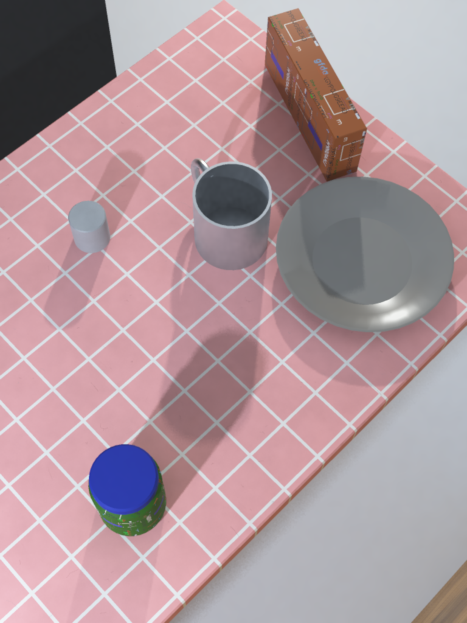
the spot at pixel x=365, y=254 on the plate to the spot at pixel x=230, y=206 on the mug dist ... 17 centimetres
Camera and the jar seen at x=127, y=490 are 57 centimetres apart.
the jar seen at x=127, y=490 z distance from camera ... 57 centimetres
